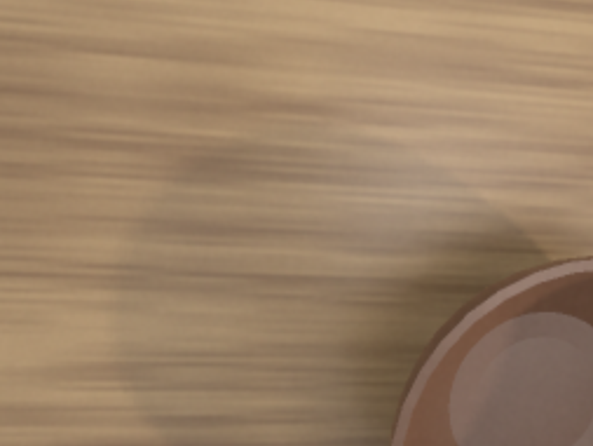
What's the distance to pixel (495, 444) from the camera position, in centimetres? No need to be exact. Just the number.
22
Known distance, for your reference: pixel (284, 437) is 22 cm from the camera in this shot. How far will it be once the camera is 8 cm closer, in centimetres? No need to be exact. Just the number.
14
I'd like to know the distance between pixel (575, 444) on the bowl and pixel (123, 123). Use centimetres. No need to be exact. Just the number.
18
